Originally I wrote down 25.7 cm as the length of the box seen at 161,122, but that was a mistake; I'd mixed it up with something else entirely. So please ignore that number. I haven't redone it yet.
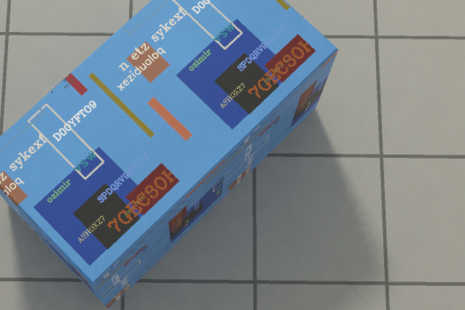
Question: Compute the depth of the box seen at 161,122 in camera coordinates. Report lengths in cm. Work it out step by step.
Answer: Real size: about 13.1 cm
Opposite edges: (39, 236), (285, 0)
Size in pixels = sqrt((285 - 39)^2 + (236 - 0)^2) = 341 px
Focal length: about 1020 px
Distance = focal length * real size / size in pixels = 1020 * 13.1 / 341 = 39.2 cm
